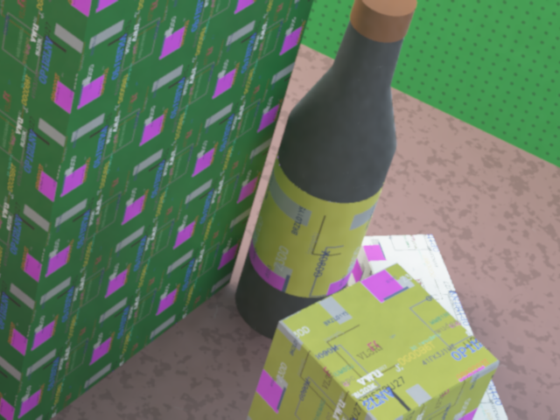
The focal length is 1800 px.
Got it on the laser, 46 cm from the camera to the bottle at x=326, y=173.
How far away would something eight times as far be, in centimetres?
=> 368 cm
